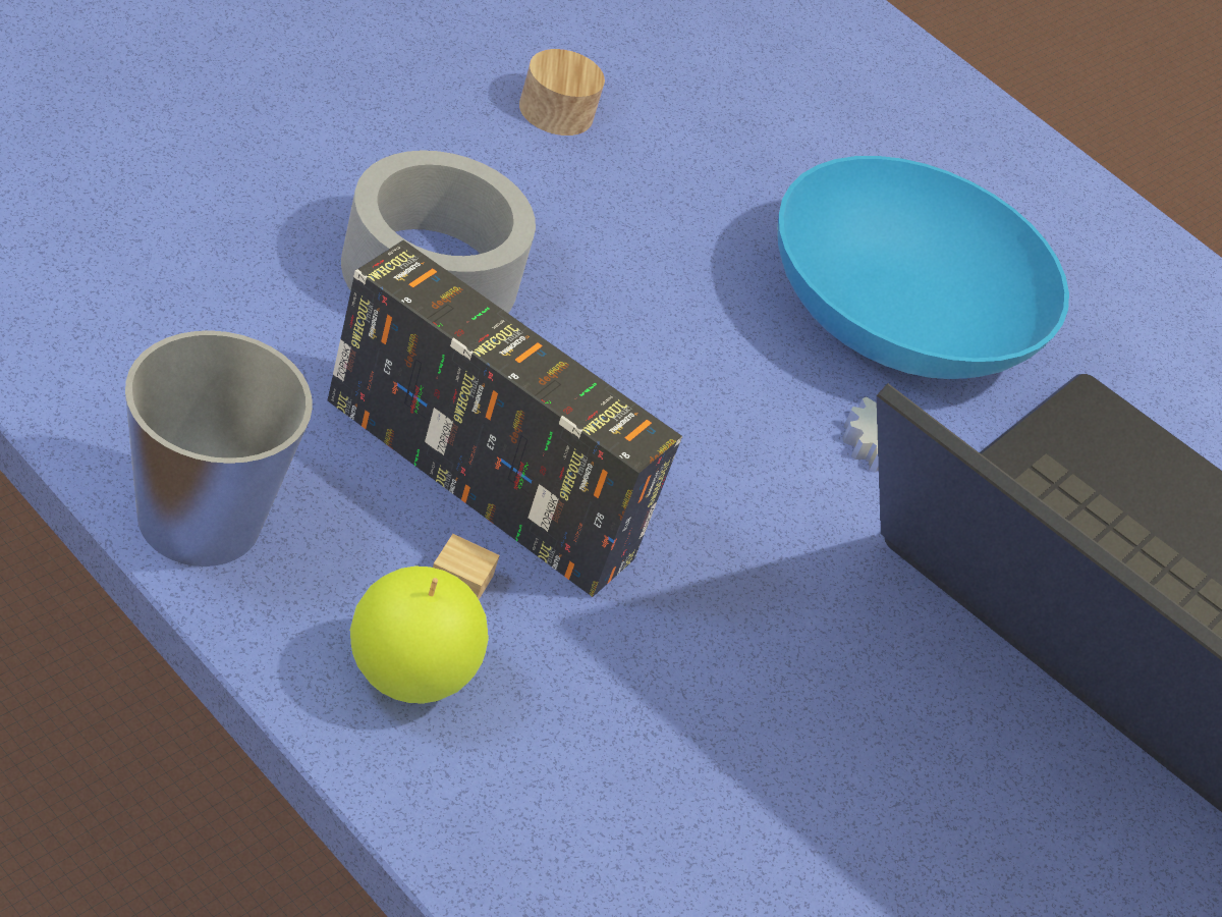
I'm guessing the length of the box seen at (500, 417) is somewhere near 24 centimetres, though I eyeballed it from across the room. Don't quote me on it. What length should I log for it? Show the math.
Depth ≈ 103.4 cm
Edge pixels: (346, 311), (648, 524)
Span in pixels = √((648 - 346)² + (524 - 311)²) = 370 px
Focal length ≈ 2080 px
Physical span = depth × span in pixels / focal length = 103.4 × 370 / 2080 = 18.4 cm
